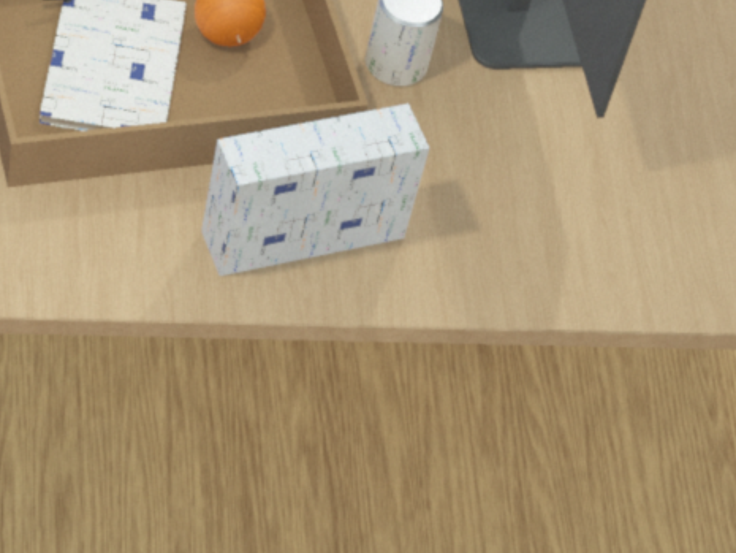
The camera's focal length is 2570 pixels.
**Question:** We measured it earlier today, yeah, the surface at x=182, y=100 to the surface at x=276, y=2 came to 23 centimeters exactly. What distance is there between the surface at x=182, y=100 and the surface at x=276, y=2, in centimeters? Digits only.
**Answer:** 23

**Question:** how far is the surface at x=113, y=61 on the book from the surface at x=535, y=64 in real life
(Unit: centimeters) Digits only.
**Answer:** 59

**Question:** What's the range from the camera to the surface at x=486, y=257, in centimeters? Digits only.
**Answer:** 336

